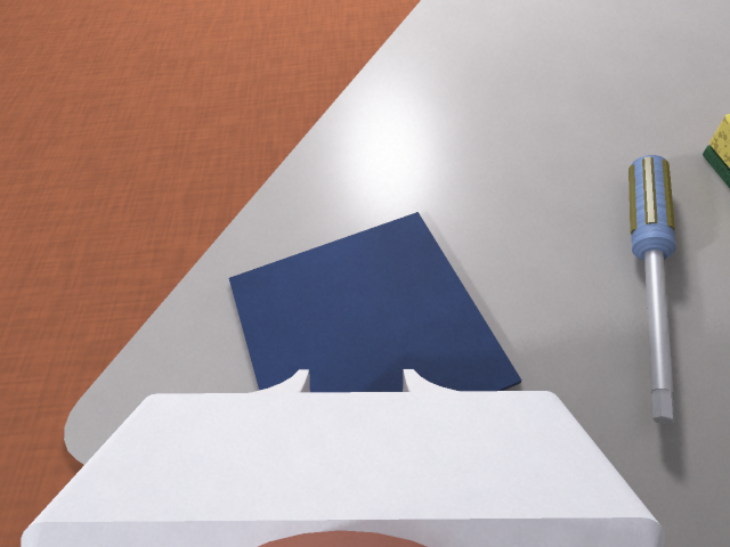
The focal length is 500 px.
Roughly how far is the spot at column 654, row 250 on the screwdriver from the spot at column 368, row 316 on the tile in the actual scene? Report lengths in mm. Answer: 117 millimeters
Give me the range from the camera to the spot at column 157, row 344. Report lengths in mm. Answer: 208 millimeters
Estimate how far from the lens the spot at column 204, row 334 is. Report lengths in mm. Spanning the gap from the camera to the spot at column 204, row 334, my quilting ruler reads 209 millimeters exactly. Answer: 209 millimeters
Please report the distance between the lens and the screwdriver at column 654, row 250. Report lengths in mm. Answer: 200 millimeters
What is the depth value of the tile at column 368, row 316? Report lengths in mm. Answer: 204 millimeters
